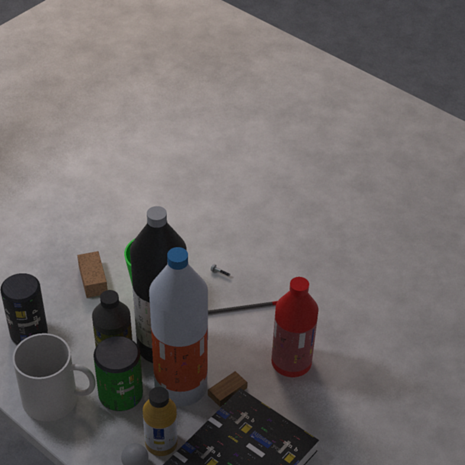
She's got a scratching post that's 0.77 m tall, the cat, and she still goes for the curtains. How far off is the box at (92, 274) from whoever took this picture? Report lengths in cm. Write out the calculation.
Real size ≈ 4.1 cm
Edges: (81, 277), (103, 271)
Size in pixels = √((103 − 81)² + (277 − 271)²) = 23 px
Focal length ≈ 1040 px
Distance = focal length × real size / size in pixels = 1040 × 4.1 / 23 = 185.4 cm
